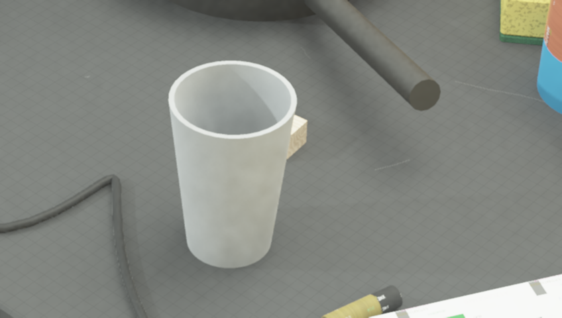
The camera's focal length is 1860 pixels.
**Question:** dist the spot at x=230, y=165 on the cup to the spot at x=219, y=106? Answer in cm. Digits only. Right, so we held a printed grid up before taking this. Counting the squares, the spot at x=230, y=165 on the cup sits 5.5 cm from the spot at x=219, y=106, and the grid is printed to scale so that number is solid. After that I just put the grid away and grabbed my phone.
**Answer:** 5.5

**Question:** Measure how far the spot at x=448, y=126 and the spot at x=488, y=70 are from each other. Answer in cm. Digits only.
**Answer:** 6.1

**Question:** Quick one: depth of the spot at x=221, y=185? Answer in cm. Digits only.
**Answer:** 90.1

